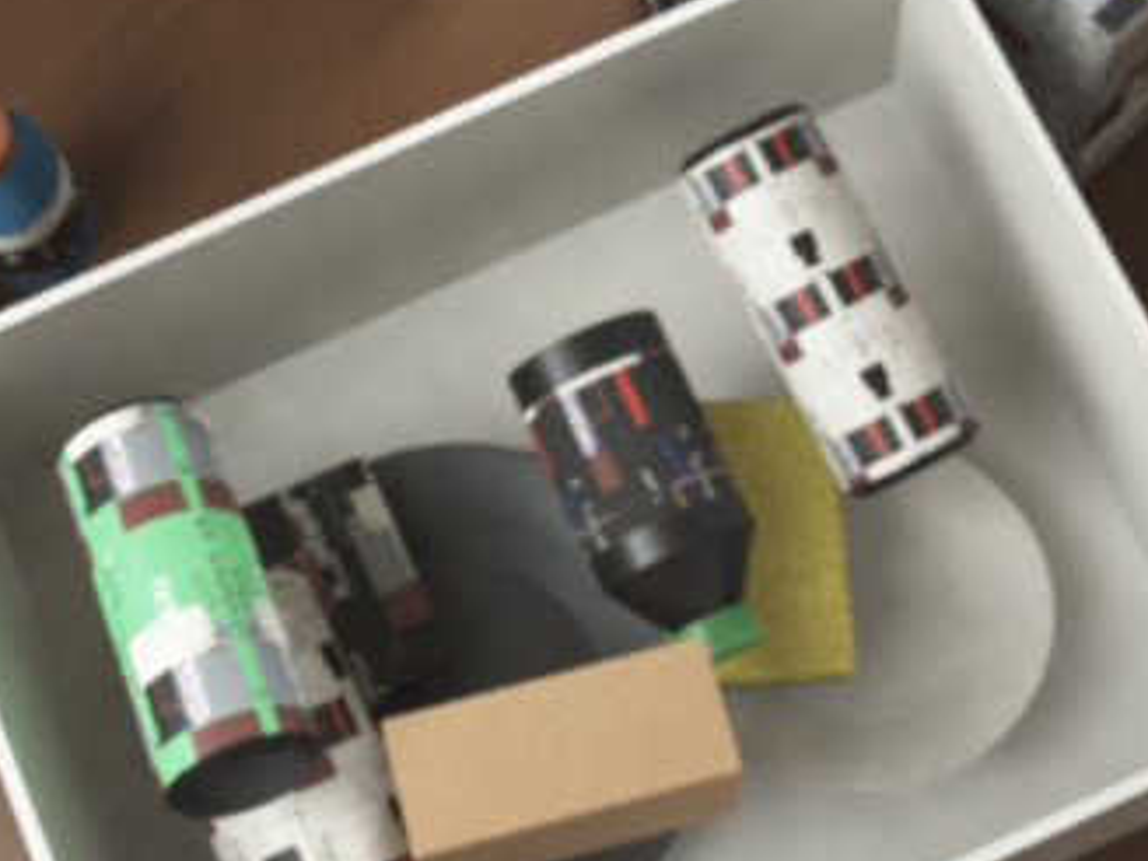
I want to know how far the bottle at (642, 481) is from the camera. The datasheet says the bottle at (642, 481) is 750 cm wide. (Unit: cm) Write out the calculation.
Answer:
750 cm can't be right, so I'll go by the picture.
Real span ≈ 5.6 cm
Edge pixels: (574, 531), (724, 462)
Span in pixels = √((724 − 574)² + (531 − 462)²) = 165 px
Focal length ≈ 3070 px
Depth = focal length × real span / span in pixels = 3070 × 5.6 / 165 = 104.2 cm
